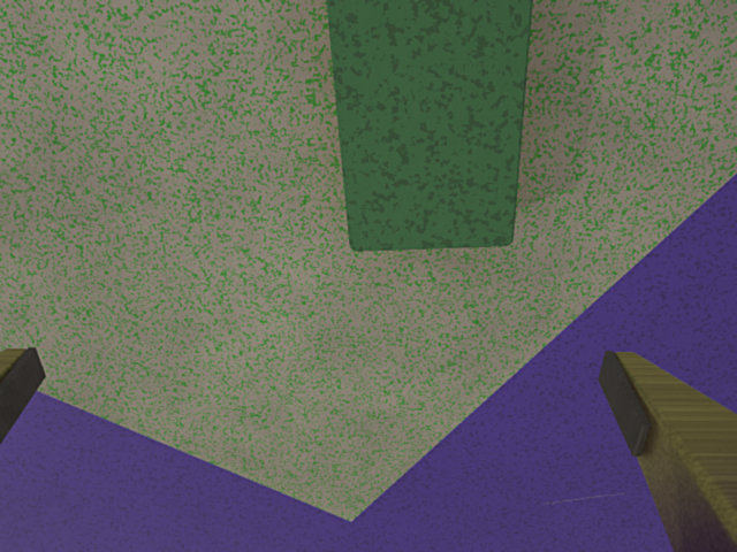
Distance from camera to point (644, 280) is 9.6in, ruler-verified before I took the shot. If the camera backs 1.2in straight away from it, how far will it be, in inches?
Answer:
10.8in
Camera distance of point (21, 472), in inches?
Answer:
12.8in
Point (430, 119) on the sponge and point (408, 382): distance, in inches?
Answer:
5.2in
